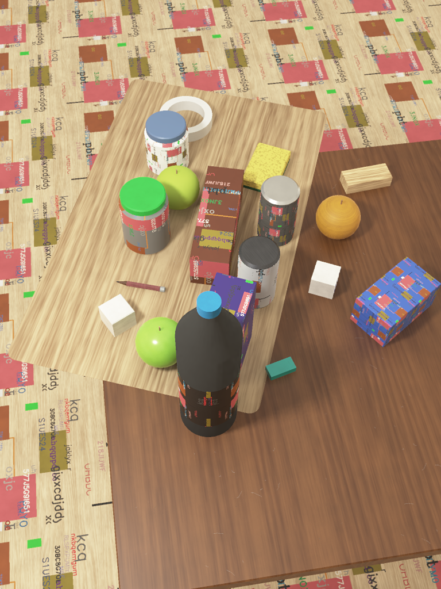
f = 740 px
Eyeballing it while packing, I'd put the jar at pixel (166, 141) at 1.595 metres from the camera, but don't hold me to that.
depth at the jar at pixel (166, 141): 1.341 metres
